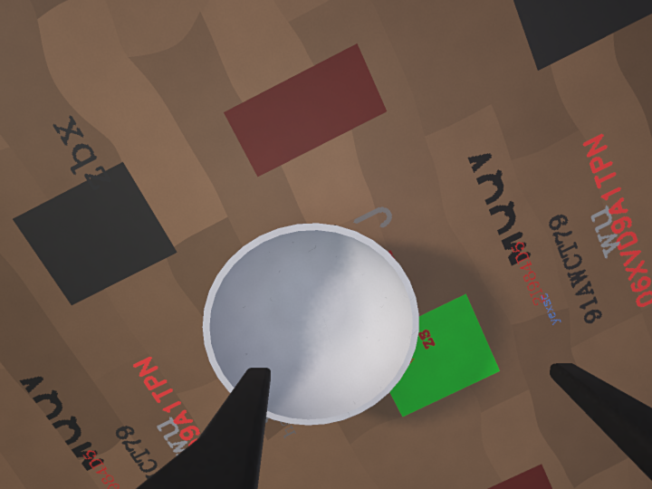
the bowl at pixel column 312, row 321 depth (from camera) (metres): 0.228
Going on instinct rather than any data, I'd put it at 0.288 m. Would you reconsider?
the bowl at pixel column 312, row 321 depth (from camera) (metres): 0.228
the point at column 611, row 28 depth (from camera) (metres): 0.209
